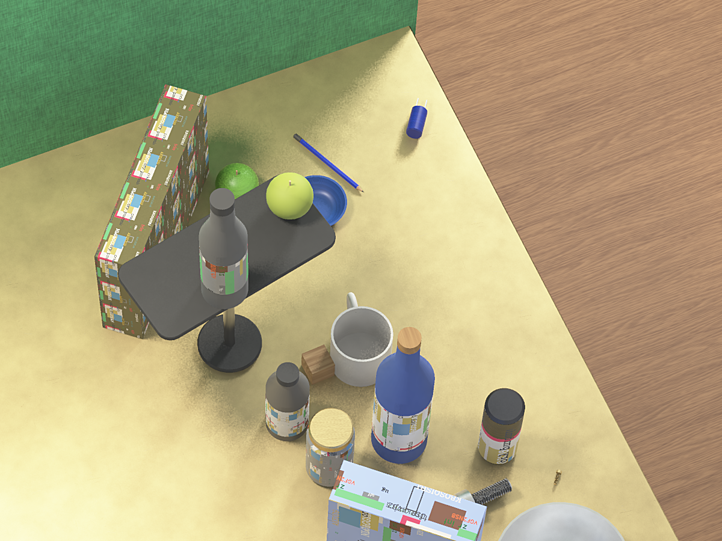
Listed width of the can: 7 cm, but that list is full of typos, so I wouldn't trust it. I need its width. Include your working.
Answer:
Depth ~ 354.7 cm
Edge pixels: (481, 422), (520, 429)
Span in pixels = sqrt((520 - 481)**2 + (429 - 422)**2) = 40 px
Focal length ~ 2710 px
Real span = depth * span in pixels / focal length = 354.7 * 40 / 2710 = 5.2 cm
